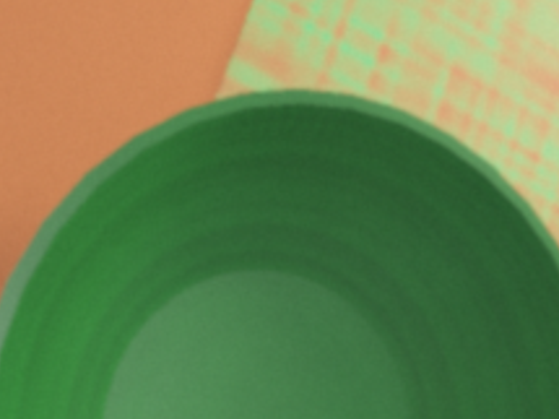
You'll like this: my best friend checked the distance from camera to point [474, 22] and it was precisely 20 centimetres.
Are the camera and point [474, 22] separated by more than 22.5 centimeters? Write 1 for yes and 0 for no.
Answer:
0
